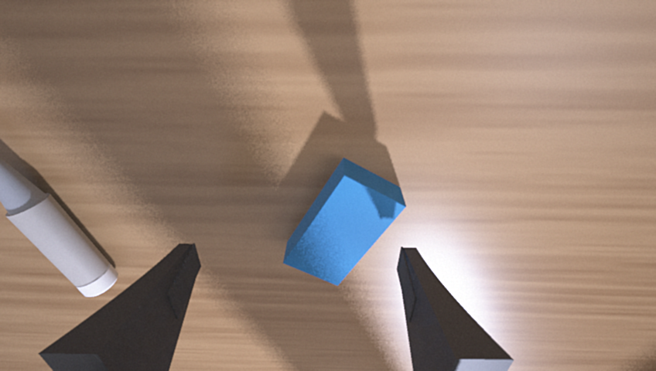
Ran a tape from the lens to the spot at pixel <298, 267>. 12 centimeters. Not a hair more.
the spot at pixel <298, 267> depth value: 12 centimeters
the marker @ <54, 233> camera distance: 12 centimeters
